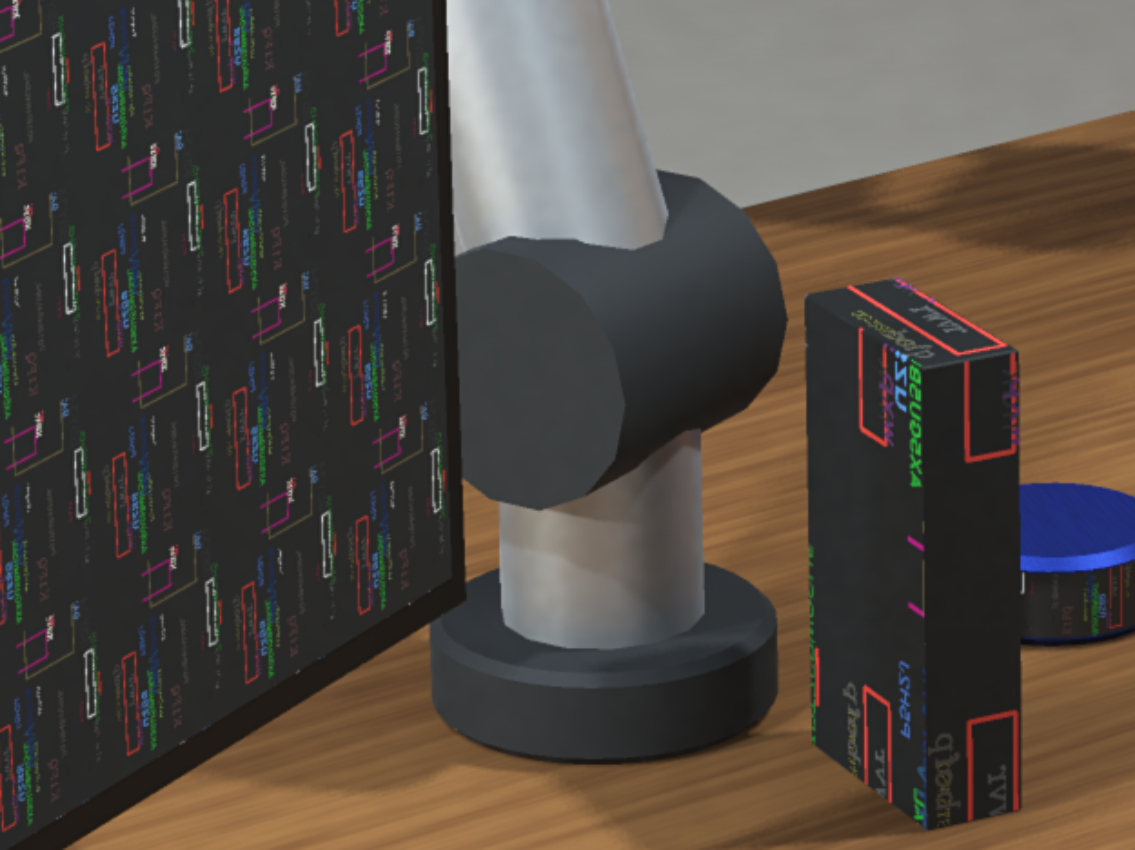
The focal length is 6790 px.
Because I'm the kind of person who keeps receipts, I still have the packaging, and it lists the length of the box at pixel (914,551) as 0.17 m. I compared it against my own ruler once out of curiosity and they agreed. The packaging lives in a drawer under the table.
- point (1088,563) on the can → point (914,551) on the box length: 0.17 m
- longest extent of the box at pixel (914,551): 0.17 m
